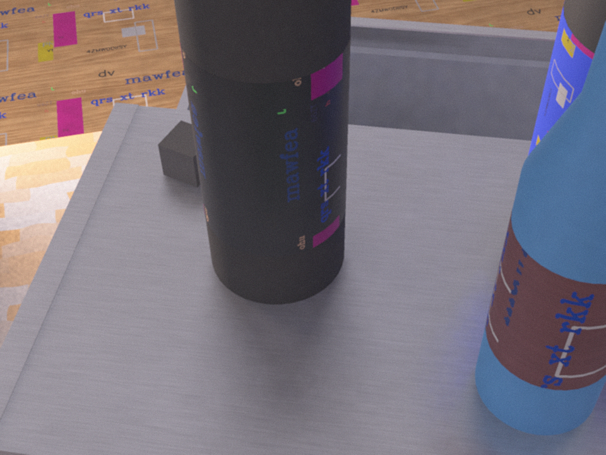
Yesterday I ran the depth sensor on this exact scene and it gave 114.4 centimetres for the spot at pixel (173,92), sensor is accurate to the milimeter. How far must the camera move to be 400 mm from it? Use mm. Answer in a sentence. That comes to 744 mm.
